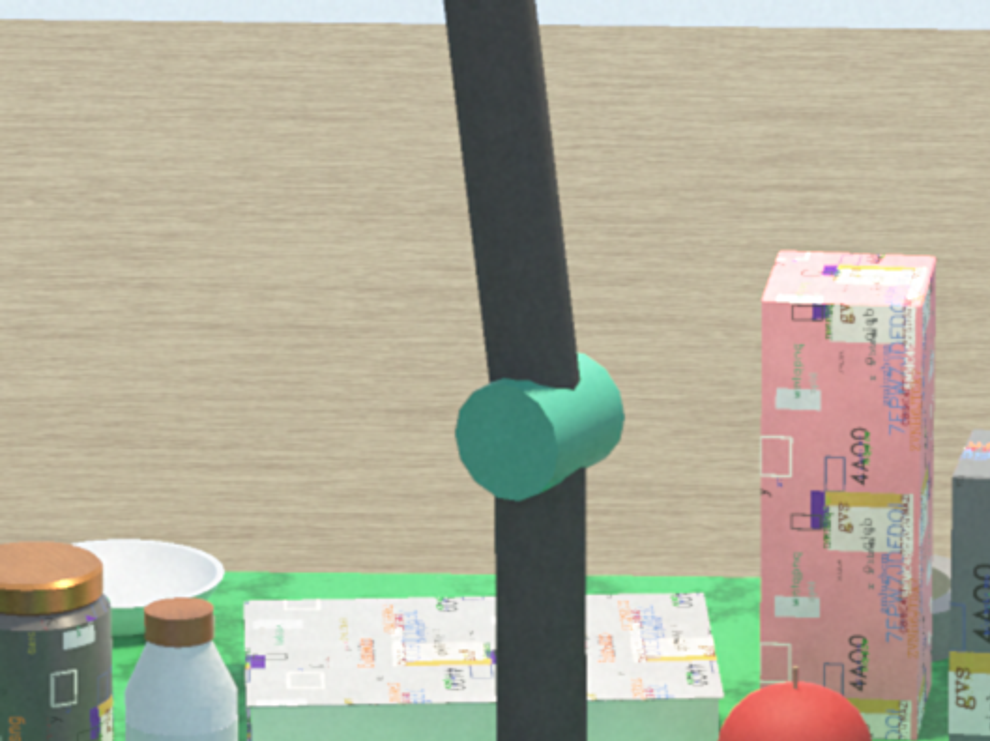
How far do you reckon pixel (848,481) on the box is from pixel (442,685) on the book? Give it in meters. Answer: Roughly 0.21 meters
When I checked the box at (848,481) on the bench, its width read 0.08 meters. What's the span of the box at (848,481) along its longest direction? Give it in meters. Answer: Roughly 0.21 meters
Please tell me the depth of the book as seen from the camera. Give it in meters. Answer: Roughly 3.75 meters
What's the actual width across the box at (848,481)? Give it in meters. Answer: 0.08 meters
